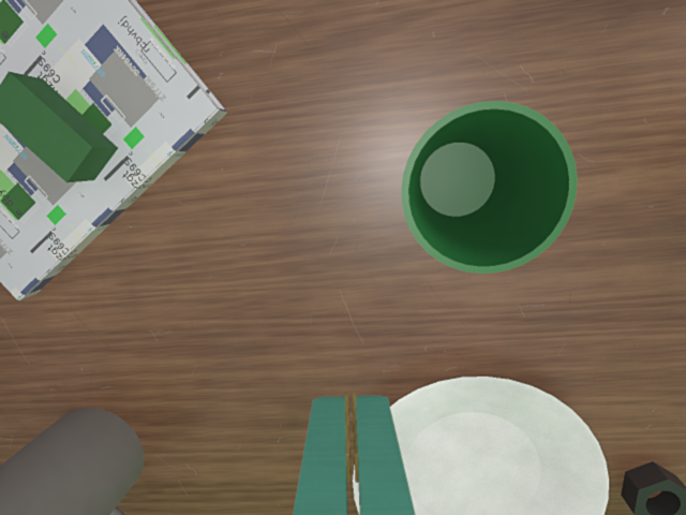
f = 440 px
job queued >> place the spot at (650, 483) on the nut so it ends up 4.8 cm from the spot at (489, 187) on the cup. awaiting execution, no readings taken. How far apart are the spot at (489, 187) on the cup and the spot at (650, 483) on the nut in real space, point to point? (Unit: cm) 21.4
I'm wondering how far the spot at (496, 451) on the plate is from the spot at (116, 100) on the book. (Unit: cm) 32.7
